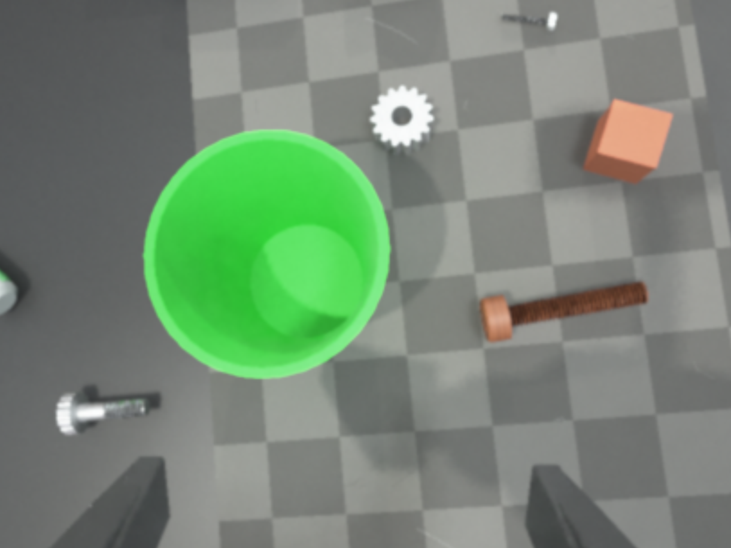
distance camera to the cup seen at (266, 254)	280 millimetres
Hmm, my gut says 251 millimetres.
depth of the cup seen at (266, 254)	280 millimetres
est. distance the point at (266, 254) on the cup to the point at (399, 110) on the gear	88 millimetres
